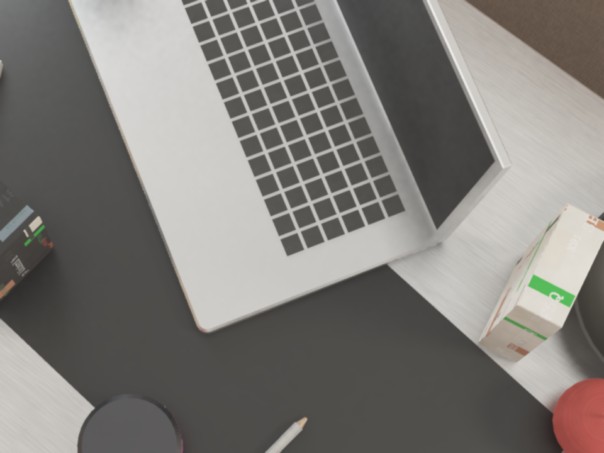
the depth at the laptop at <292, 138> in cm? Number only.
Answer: 128.9
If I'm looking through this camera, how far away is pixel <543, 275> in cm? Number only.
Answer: 110.5
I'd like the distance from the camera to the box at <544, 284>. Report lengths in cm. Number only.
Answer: 110.3
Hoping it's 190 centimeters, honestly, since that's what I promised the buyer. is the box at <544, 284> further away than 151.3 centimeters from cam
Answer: no
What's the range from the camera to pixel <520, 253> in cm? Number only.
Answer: 128.8
